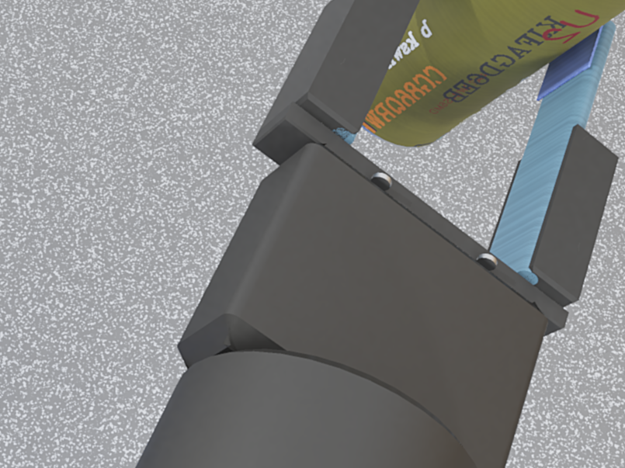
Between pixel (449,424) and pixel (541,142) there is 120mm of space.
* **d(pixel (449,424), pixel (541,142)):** 120mm
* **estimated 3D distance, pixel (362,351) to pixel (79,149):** 1599mm
